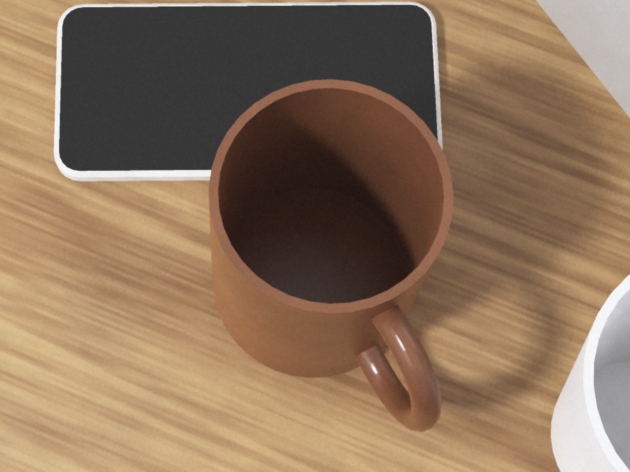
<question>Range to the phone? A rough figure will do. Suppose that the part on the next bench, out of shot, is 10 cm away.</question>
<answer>59 cm</answer>
